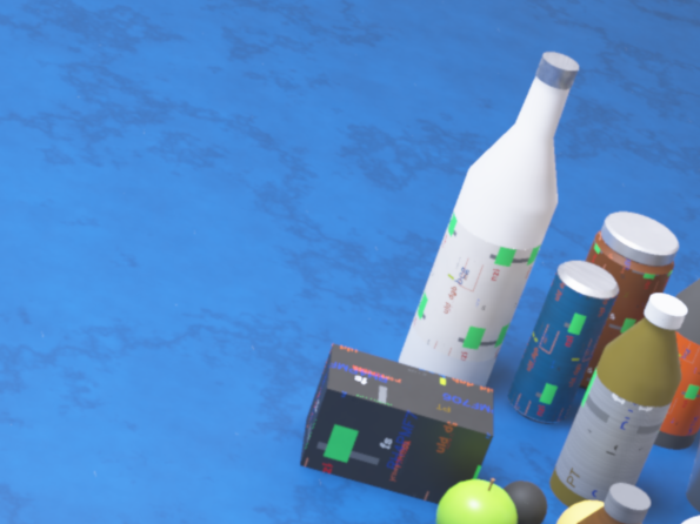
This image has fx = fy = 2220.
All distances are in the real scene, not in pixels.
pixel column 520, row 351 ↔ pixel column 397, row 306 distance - 0.4 feet
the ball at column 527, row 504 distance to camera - 5.5 feet
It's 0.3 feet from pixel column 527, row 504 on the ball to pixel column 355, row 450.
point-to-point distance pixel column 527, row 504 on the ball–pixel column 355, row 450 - 0.3 feet
